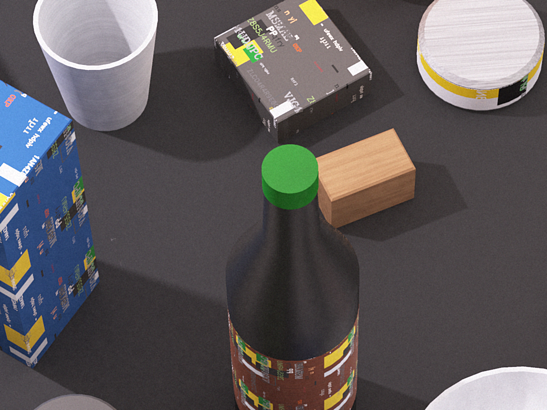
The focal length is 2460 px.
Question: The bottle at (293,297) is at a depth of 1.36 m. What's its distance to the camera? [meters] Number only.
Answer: 1.36

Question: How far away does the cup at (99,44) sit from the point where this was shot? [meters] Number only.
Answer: 1.67

